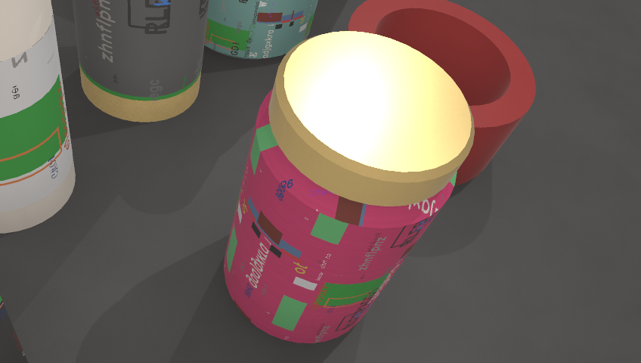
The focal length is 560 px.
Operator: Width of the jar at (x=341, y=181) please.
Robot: 5.9 centimeters
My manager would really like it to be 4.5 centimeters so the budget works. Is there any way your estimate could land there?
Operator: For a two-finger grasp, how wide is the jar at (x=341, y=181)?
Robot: 5.9 centimeters
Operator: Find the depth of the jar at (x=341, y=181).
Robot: 14.9 centimeters
